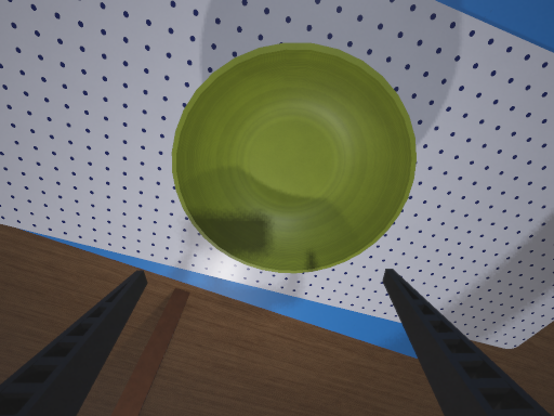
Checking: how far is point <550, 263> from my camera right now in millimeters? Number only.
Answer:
245
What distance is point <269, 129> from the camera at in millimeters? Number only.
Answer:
185
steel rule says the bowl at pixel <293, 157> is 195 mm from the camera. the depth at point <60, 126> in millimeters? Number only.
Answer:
192
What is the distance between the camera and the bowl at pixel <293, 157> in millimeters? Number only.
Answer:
195
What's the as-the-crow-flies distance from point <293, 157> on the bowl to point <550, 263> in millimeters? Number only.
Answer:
283
